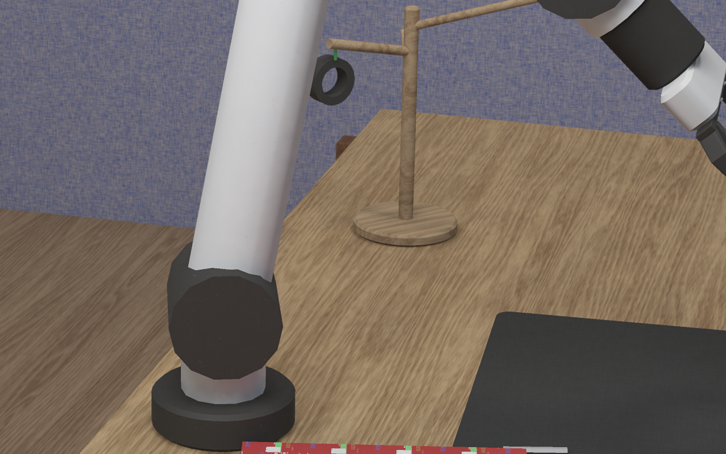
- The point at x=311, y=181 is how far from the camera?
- About 510 centimetres from the camera.
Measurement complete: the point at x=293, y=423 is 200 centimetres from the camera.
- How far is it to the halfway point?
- That comes to 100 centimetres.
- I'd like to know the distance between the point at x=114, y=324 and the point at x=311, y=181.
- 65 centimetres
